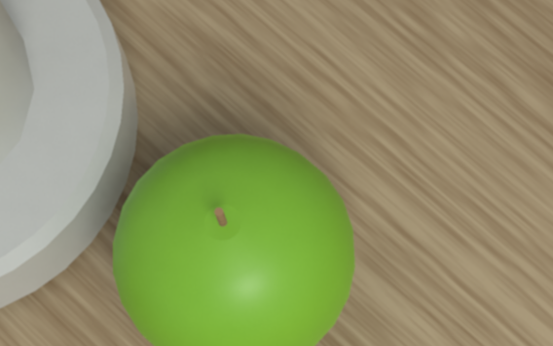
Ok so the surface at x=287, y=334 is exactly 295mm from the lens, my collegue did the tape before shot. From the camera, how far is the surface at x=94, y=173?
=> about 324mm
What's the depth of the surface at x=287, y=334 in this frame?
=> 295mm
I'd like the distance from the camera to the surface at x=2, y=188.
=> about 323mm
